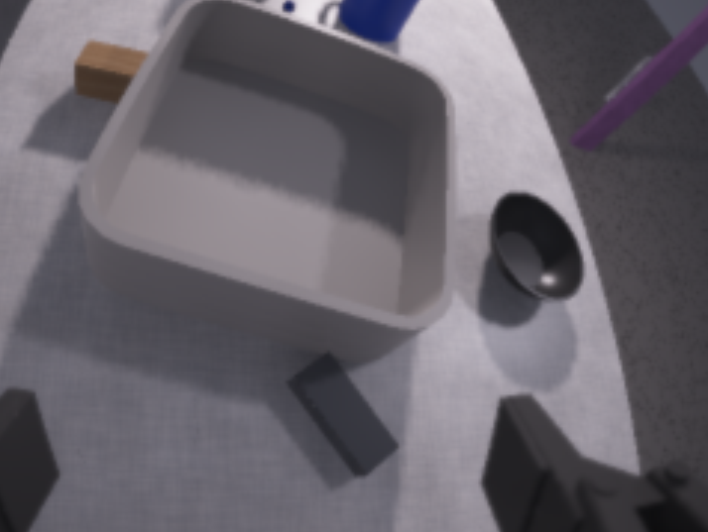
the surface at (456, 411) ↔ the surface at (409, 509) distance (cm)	7.8
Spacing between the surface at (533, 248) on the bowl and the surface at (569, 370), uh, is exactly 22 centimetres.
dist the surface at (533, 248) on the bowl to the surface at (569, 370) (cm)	22
